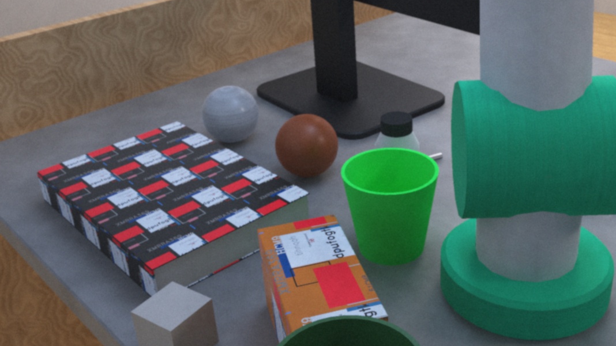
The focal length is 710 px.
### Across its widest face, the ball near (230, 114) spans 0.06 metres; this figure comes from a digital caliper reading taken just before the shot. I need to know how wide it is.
0.06 metres

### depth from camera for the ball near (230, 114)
The depth is 0.74 metres.

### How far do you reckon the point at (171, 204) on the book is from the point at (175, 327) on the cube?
Straight line: 0.17 metres.

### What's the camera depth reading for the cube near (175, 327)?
0.46 metres from the camera.

